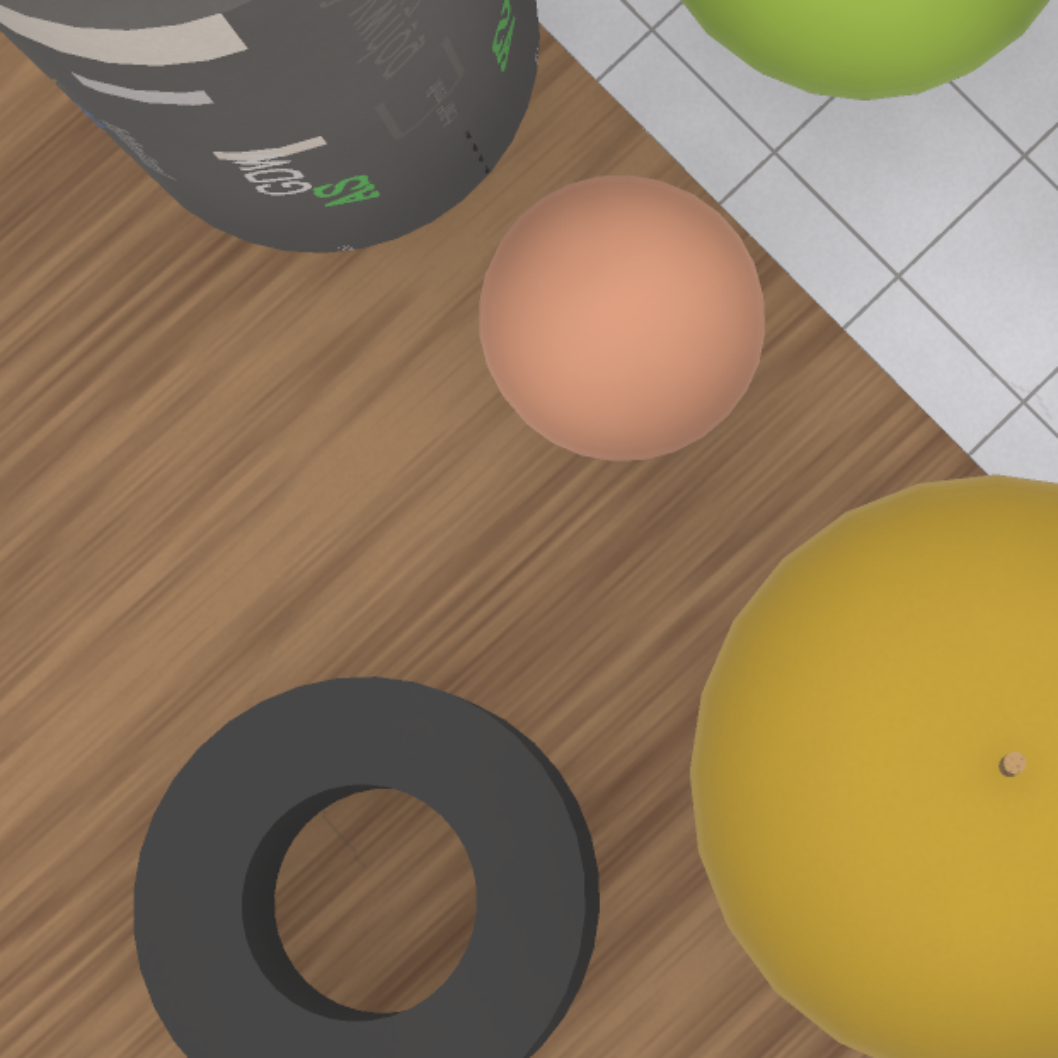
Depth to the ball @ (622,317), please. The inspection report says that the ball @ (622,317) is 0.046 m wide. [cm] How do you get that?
True size: about 4.6 cm (your figure)
Opposite edges: (479, 318), (764, 318)
Size in pixels = 764 - 479 = 285 px
Focal length: about 2460 px
Depth = focal length * true size / size in pixels = 2460 * 4.6 / 285 = 39.7 cm
